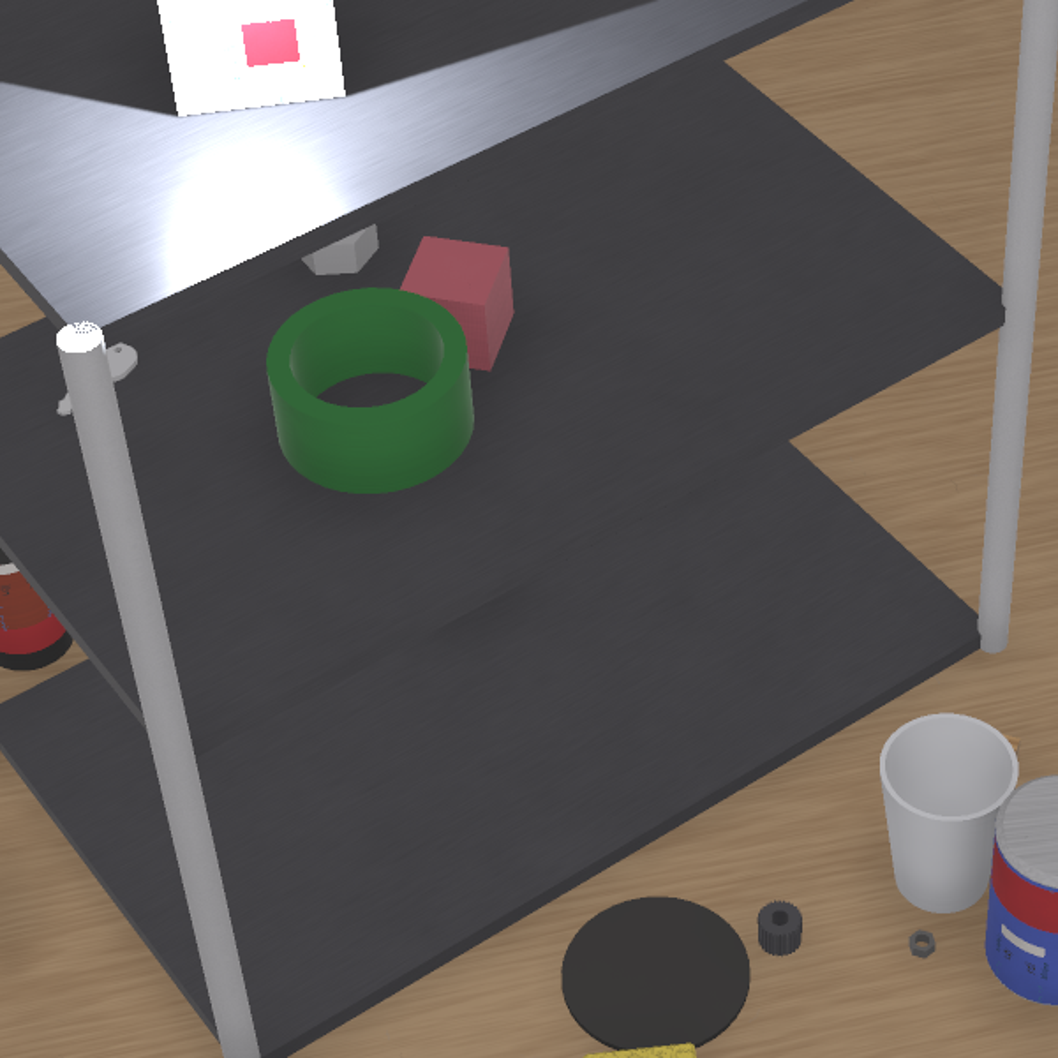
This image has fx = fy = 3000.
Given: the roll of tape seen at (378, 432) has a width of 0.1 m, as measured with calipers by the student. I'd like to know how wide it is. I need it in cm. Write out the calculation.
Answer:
True size = 10.0 cm (your figure)
So the width is 10.0 cm.
